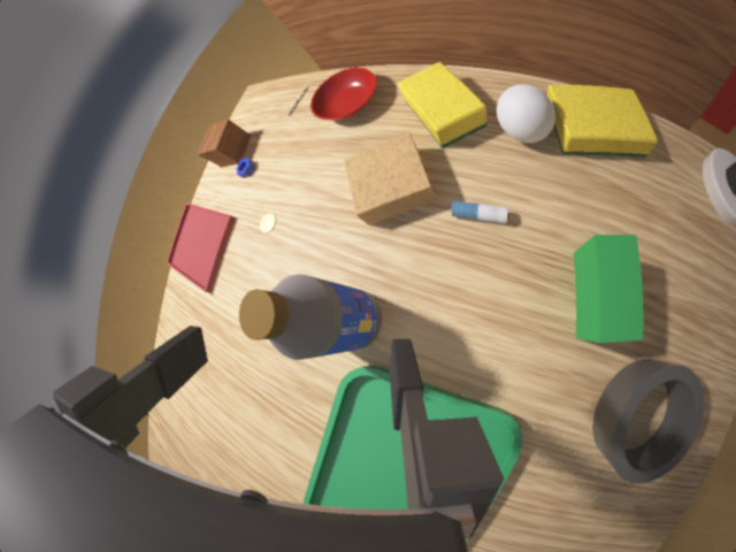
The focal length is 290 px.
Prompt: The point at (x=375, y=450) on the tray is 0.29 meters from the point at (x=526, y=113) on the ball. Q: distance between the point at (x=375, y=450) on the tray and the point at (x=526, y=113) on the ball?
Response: I get 0.29 meters.

